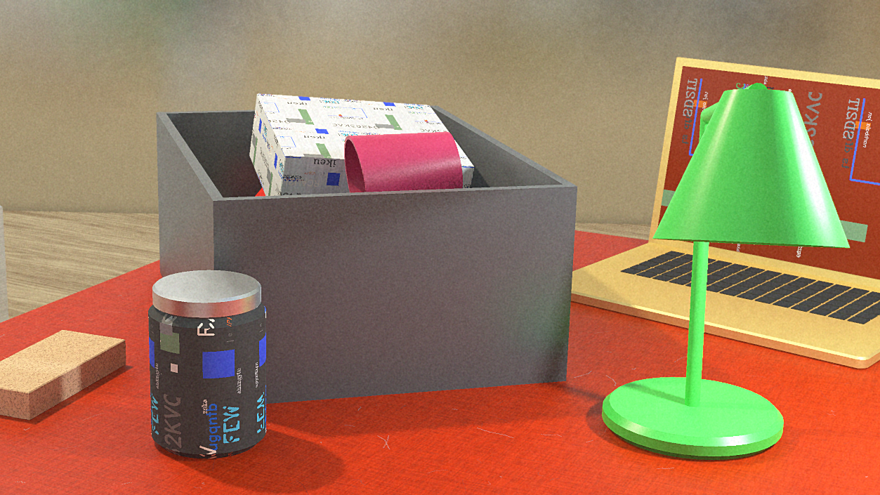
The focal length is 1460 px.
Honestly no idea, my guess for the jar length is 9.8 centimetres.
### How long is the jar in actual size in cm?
13.9 centimetres.

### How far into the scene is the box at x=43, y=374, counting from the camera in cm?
116.6 centimetres.

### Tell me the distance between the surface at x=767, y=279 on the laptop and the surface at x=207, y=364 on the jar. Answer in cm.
70.5 centimetres.

